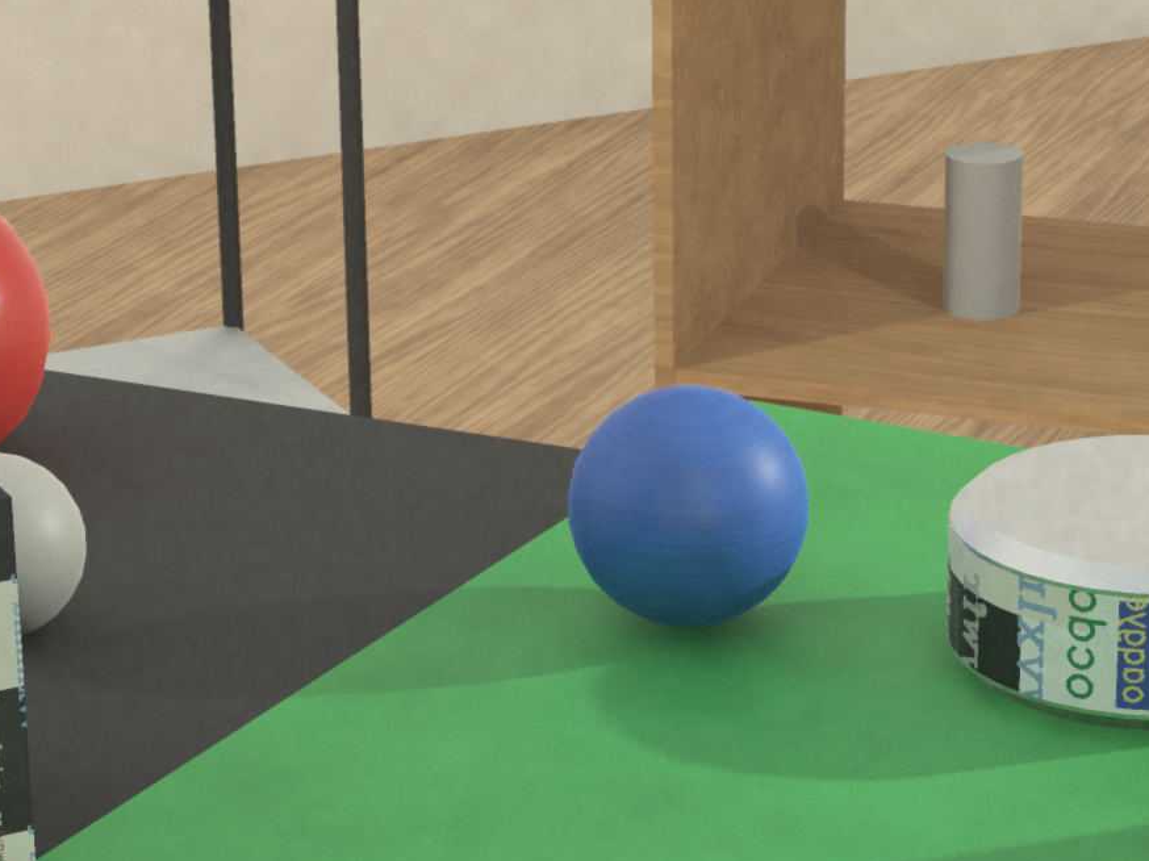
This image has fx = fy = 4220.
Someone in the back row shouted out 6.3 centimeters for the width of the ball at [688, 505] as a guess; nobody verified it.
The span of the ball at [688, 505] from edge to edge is 5 centimeters.
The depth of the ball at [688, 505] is 86.8 centimeters.
